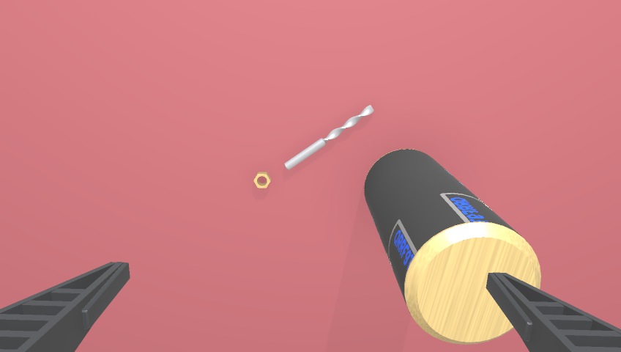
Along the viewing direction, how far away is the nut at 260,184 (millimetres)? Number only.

294

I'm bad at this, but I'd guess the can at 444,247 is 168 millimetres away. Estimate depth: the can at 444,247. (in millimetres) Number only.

165

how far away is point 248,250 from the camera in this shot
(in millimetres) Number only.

310

